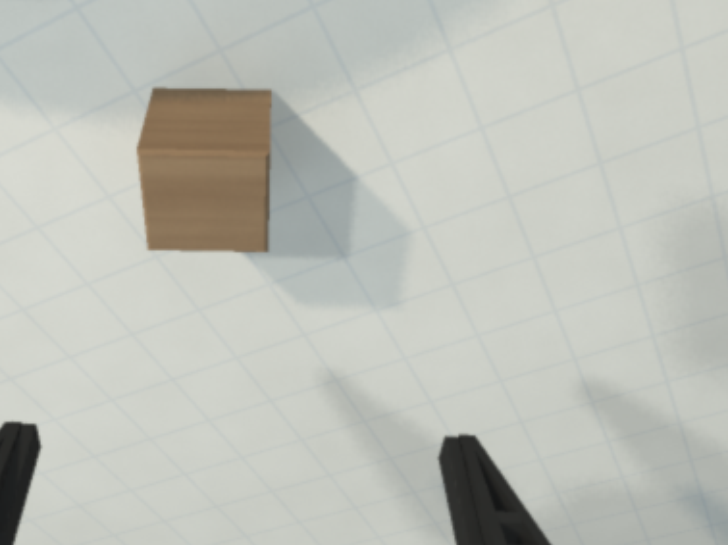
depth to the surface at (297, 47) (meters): 0.146
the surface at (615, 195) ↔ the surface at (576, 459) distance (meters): 0.098
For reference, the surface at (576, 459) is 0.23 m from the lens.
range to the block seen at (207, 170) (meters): 0.127
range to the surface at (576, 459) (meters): 0.23
